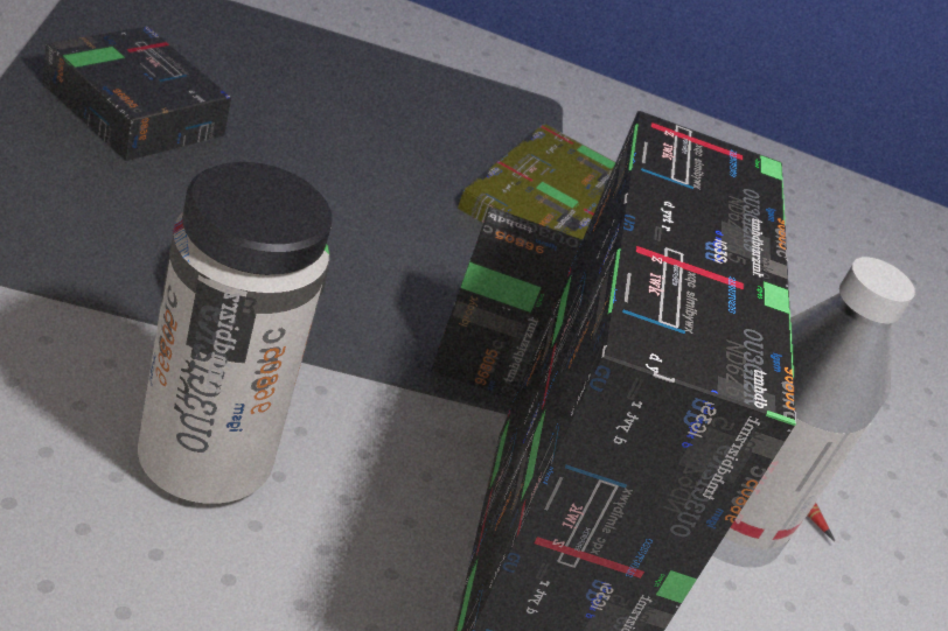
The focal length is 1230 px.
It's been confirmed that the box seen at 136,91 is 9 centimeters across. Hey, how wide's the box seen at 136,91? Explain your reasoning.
Real size = 9.0 cm (from the question)
So the width is 9.0 cm.
